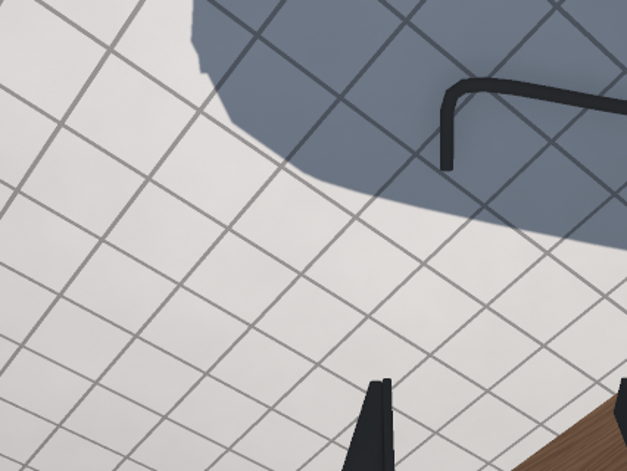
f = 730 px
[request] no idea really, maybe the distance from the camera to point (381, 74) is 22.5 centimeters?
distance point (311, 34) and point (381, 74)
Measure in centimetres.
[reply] 3.4 centimetres
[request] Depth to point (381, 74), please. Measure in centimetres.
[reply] 30.5 centimetres
